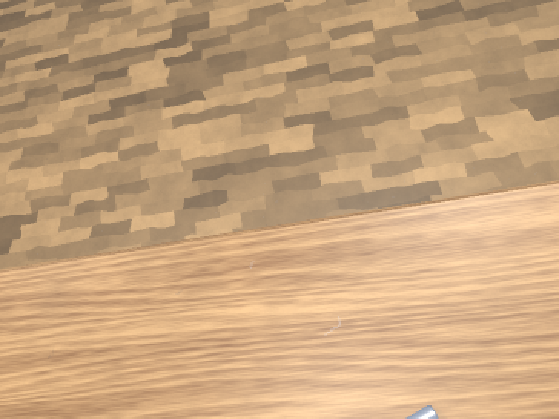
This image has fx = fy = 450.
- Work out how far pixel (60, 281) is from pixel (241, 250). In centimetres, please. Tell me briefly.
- Estimated: 8.9 cm.
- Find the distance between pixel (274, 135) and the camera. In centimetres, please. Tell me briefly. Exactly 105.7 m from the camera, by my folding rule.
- I think there's been a mix-up: it looks like 105.7 cm, not 105.7 m.
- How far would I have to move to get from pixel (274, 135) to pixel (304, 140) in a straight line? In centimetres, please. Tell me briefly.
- About 7.3 cm, straight-line.
